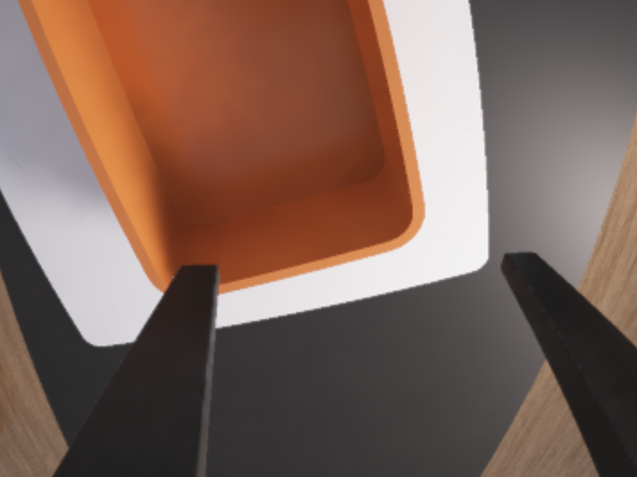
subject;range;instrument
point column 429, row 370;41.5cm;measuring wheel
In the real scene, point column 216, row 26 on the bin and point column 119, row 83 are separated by 6.3cm, point to point.
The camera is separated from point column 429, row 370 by 41.5cm.
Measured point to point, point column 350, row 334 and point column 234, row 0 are 25cm apart.
